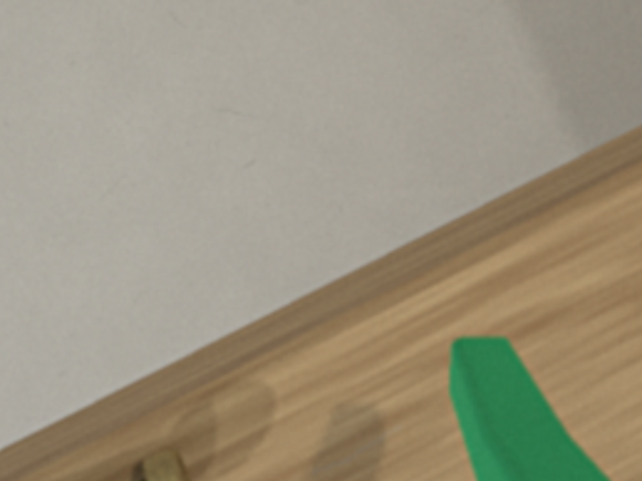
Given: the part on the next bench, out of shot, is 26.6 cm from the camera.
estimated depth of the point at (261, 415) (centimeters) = 15.1
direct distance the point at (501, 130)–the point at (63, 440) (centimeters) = 73.1
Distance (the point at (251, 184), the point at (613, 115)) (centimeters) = 34.1
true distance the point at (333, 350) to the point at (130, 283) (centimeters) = 68.1
